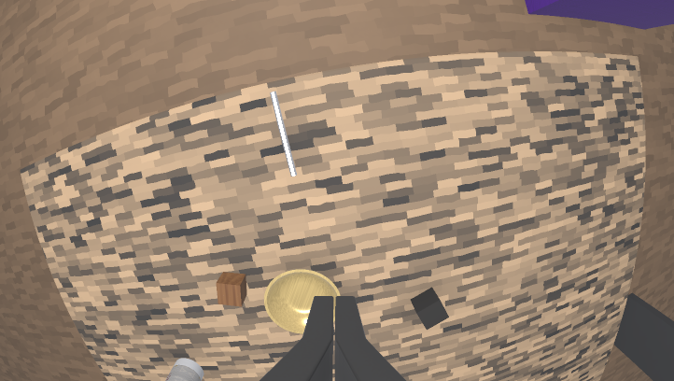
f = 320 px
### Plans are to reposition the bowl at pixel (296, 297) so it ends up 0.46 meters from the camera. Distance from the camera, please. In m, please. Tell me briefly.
Around 0.335 meters.

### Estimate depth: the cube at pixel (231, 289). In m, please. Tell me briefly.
Somewhere near 0.306 meters.

